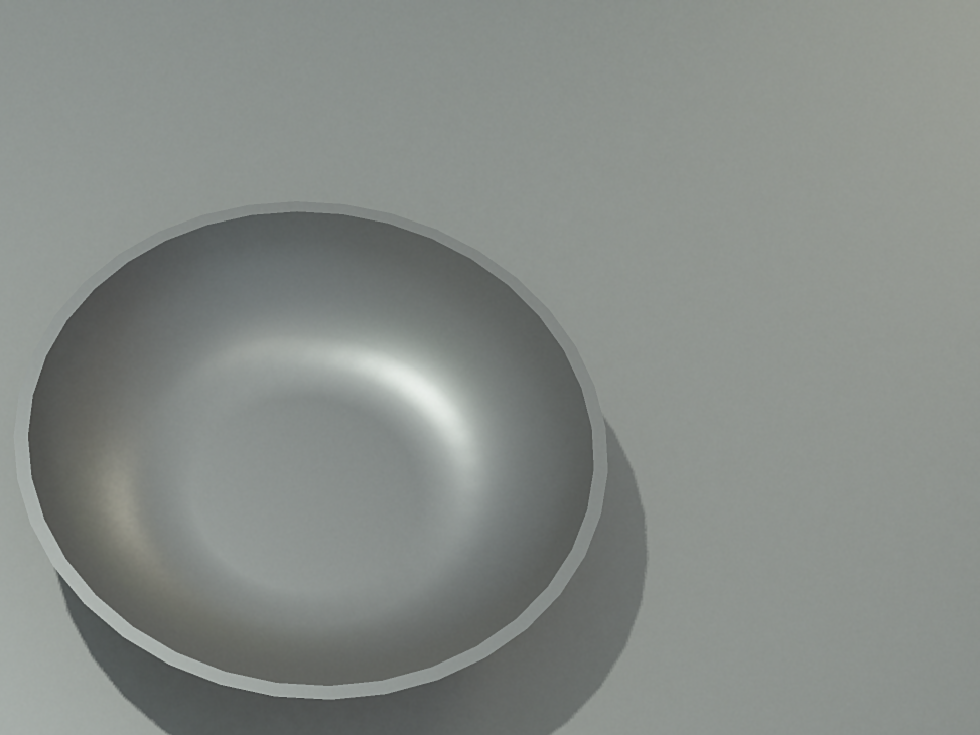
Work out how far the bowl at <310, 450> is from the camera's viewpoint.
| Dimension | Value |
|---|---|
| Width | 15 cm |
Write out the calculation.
Physical span = 15.0 cm (your figure)
Edges: (19, 392), (602, 508)
Apparent span = sqrt((602 - 19)**2 + (508 - 392)**2) = 594 px
Focal length ~ 2240 px
Depth = focal length * physical span / apparent span = 2240 * 15.0 / 594 = 56.6 cm
